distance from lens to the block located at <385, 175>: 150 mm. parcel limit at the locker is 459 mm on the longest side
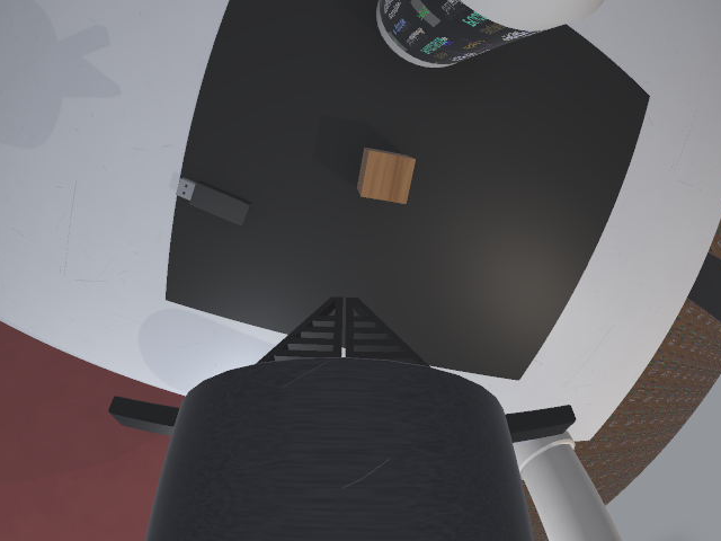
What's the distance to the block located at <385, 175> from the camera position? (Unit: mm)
150 mm
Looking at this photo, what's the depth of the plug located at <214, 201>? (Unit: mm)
Around 162 mm
